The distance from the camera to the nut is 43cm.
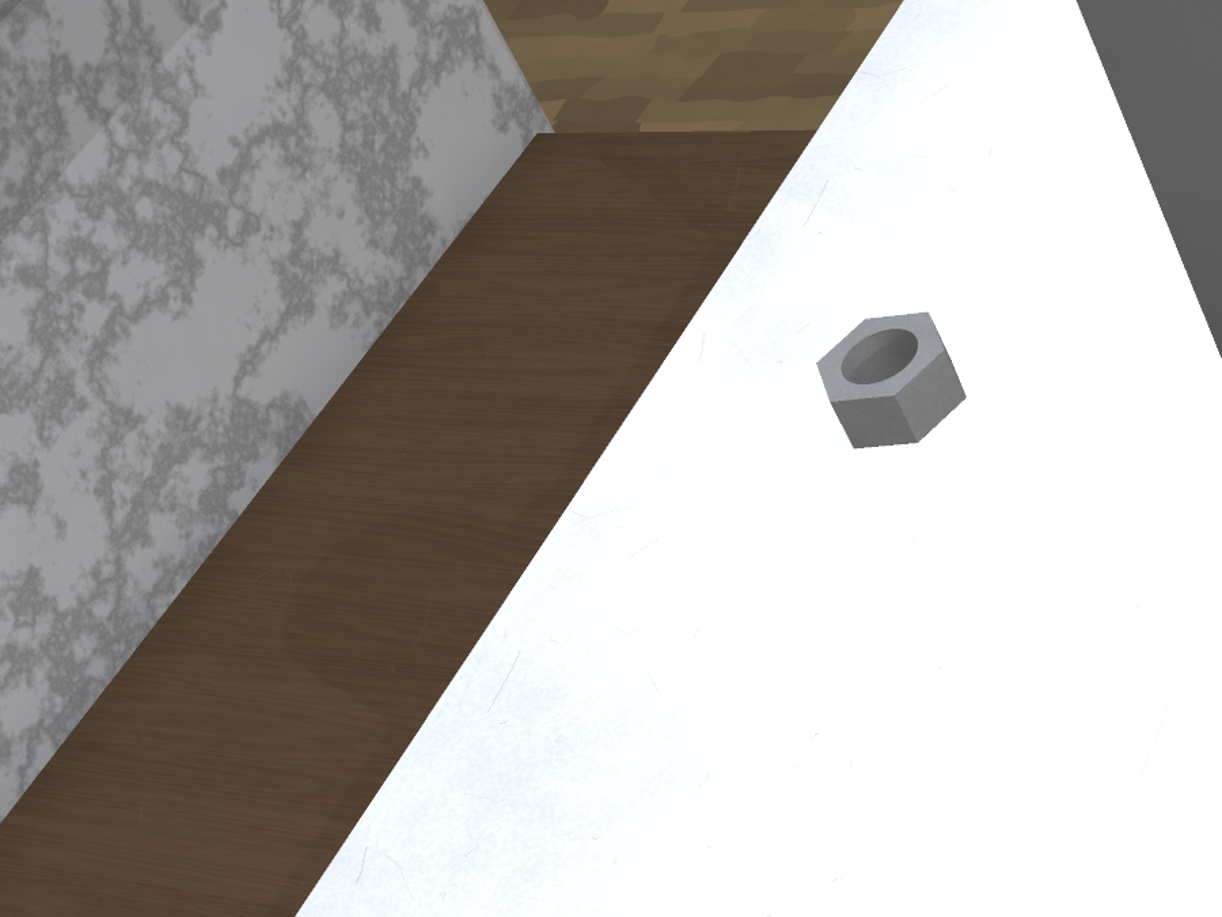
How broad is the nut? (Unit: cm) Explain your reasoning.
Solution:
Depth ≈ 43.0 cm, as given
Edge pixels: (834, 408), (948, 354)
Span in the image = √((948 - 834)² + (408 - 354)²) = 126 px
Focal length ≈ 3260 px
Actual span = depth × span in the image / focal length = 43.0 × 126 / 3260 = 1.7 cm
